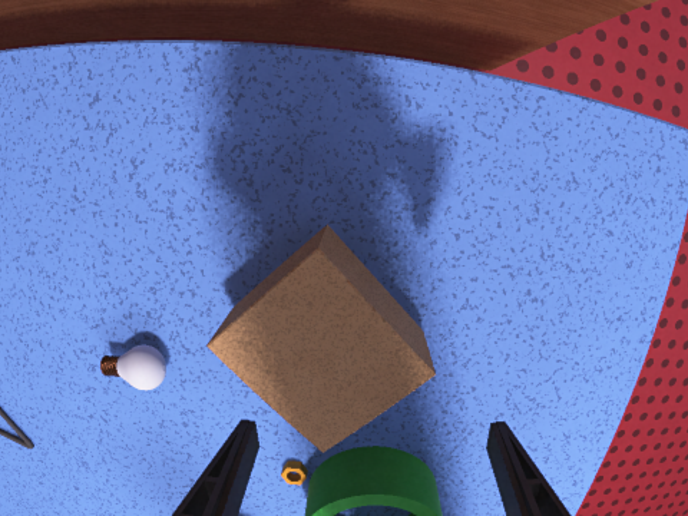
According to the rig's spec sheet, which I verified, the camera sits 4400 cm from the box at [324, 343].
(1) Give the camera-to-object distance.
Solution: Roughly 21.5 cm. The 4400 cm figure must have the wrong number or unit.
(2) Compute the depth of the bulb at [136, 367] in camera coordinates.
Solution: Around 25.5 cm
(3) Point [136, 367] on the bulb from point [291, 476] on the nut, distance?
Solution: Around 13.4 cm
